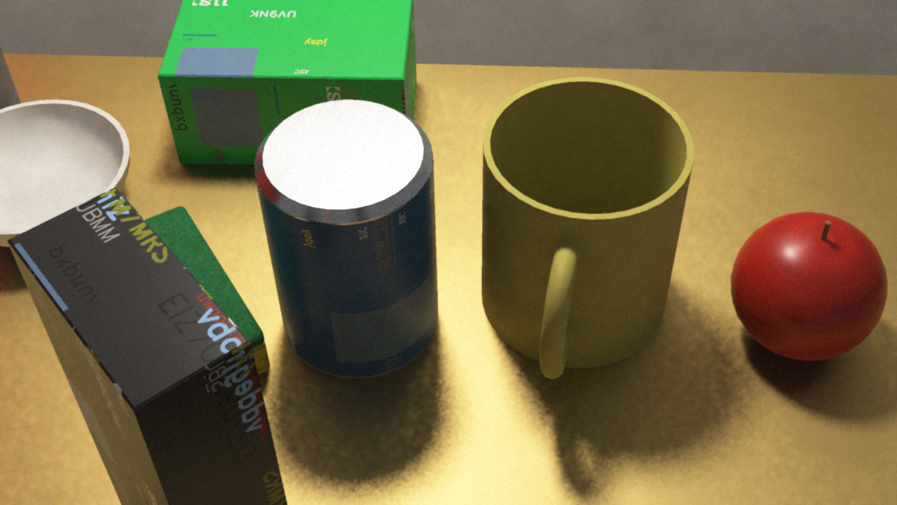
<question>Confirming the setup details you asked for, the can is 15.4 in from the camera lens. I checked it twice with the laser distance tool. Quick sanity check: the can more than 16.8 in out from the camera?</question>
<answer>no</answer>
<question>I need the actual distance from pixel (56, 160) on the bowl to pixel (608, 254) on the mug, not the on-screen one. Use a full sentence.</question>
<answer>The straight-line distance between pixel (56, 160) on the bowl and pixel (608, 254) on the mug is 10.7 in.</answer>
